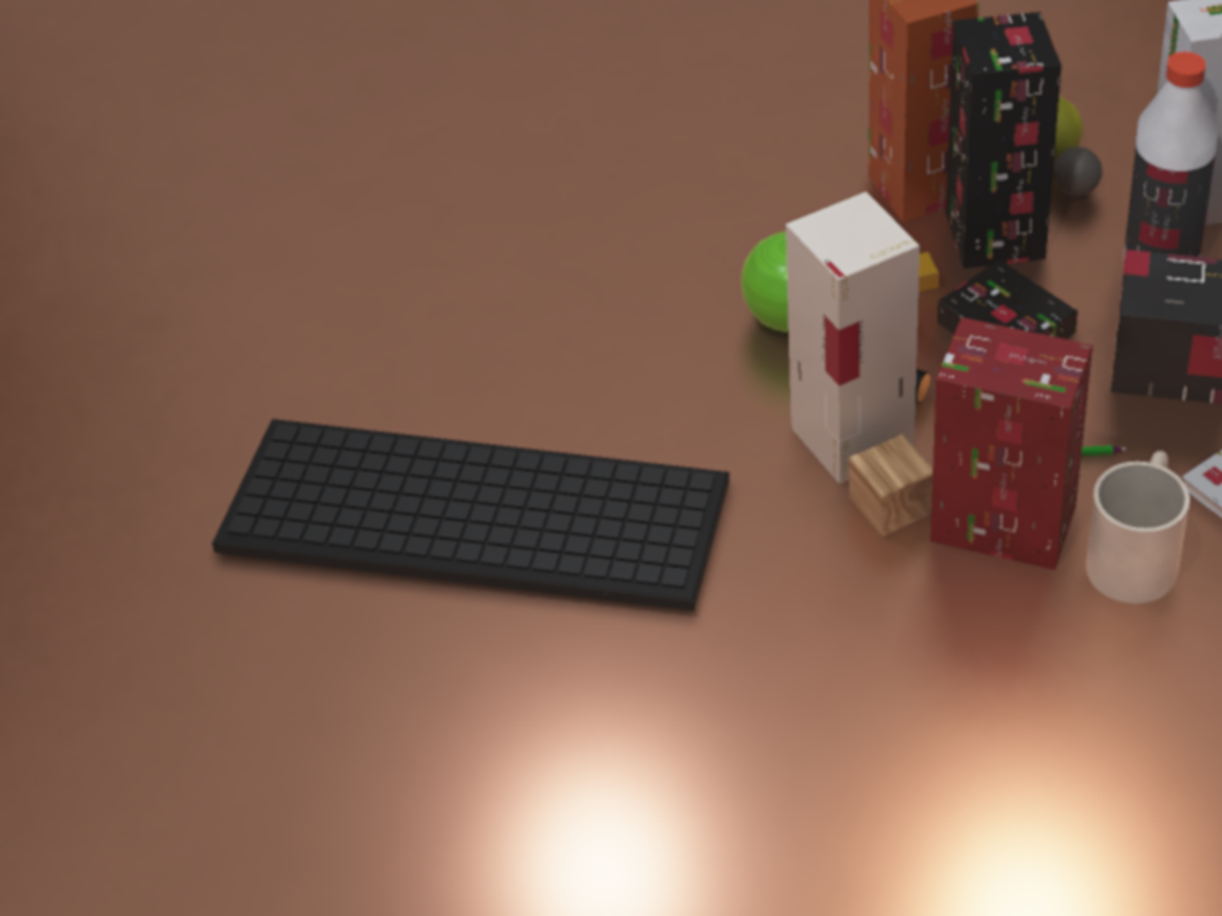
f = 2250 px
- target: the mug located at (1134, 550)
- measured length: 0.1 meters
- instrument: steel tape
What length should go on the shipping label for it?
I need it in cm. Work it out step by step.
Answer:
True size ~ 10.0 cm (given)
Answer: 10.0 cm
